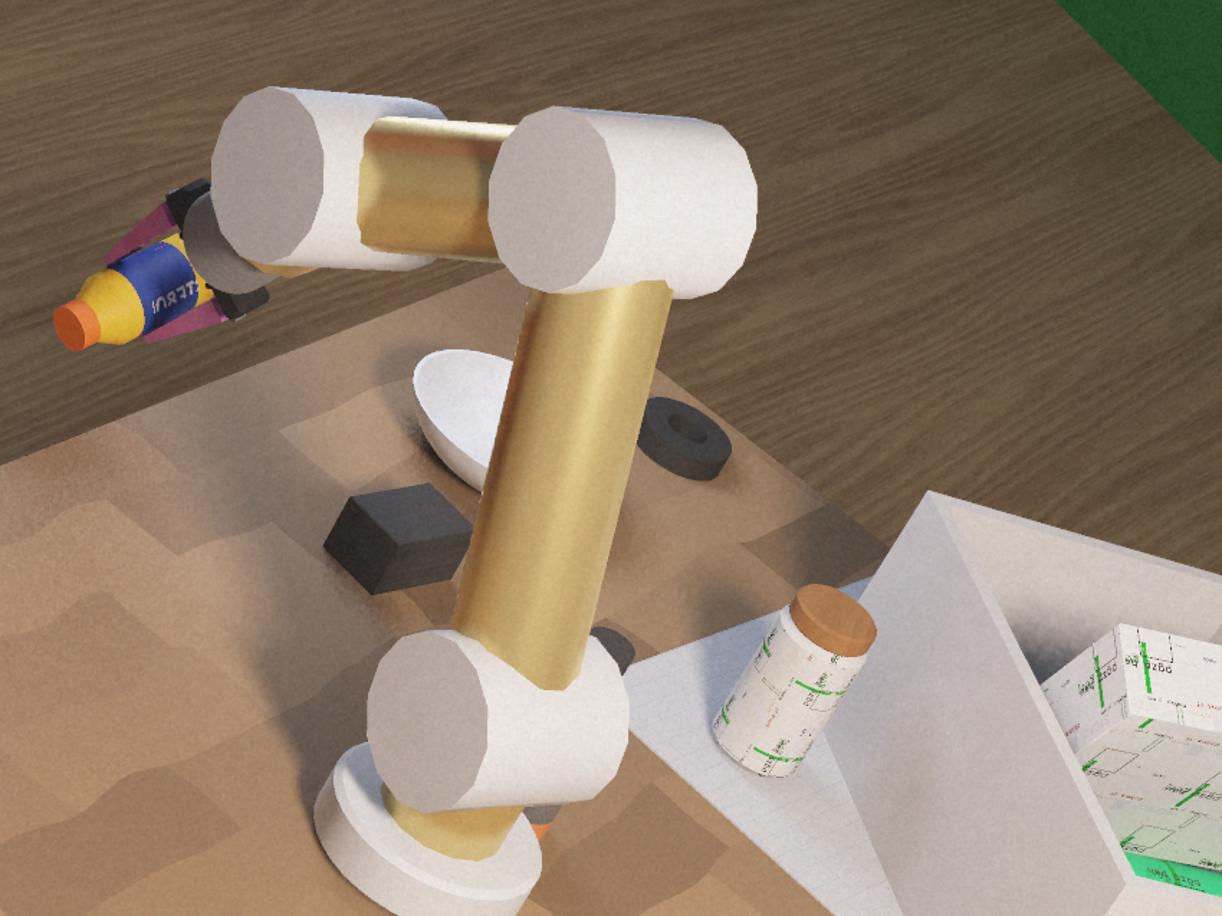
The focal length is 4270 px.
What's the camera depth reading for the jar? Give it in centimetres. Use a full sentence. Measured from the camera, the jar is 267 cm away.
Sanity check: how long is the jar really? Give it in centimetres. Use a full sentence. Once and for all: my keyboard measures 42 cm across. The longest visible dimension of the jar is 13 cm.
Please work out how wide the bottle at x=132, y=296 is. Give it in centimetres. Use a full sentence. Width-wise, the bottle at x=132, y=296 comes in at 5 cm.
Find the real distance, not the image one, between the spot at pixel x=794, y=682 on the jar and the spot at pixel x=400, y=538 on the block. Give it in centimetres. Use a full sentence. Taking depth into account, the spot at pixel x=794, y=682 on the jar and the spot at pixel x=400, y=538 on the block are 26 cm apart.
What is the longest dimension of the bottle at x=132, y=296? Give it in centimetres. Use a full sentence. The longest visible dimension of the bottle at x=132, y=296 is 10 cm.
